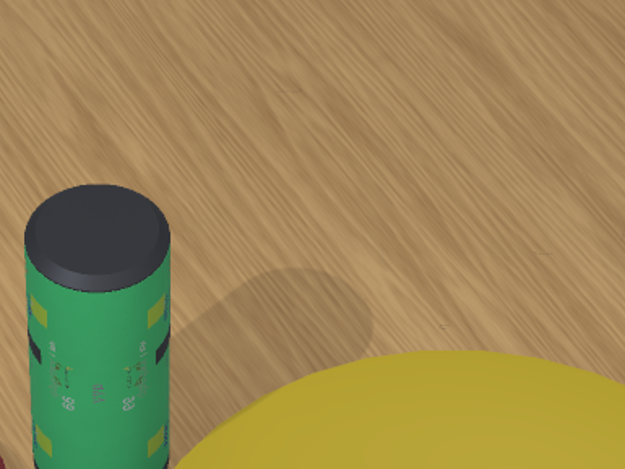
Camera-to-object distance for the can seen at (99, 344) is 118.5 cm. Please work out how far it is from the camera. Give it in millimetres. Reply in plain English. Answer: I'll go with the given 1185 mm.
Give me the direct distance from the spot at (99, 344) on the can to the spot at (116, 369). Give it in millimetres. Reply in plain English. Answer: I get 16 mm.
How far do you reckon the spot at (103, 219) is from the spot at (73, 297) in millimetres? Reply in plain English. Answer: Straight line: 33 mm.
